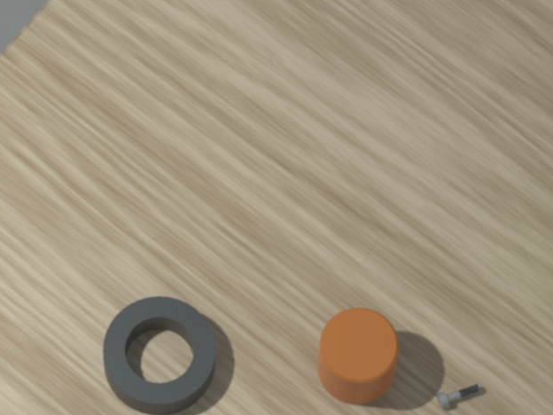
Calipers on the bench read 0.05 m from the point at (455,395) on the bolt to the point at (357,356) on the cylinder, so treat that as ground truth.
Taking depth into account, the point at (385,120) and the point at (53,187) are 0.14 m apart.
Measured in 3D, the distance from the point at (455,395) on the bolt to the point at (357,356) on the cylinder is 0.05 m.
